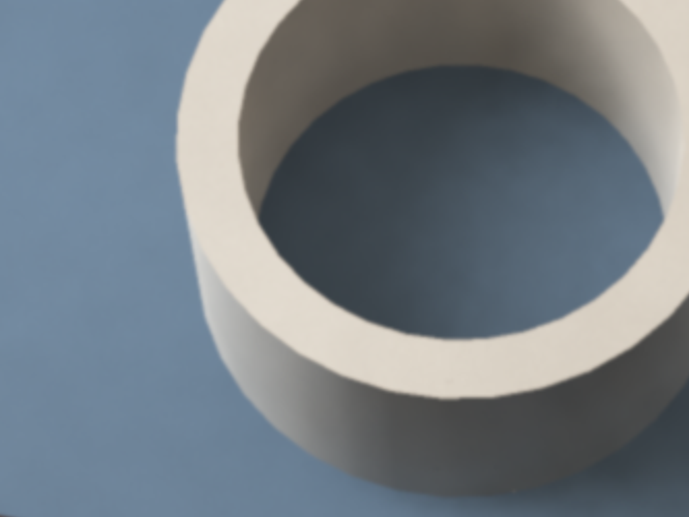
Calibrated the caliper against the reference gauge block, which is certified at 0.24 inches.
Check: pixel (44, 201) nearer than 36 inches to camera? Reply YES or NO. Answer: YES
